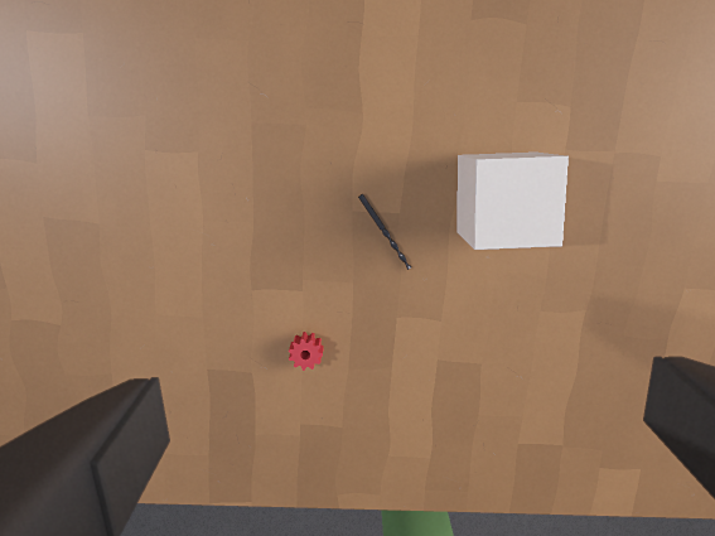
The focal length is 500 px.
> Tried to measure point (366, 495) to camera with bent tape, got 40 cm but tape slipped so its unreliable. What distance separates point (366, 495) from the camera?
33 cm
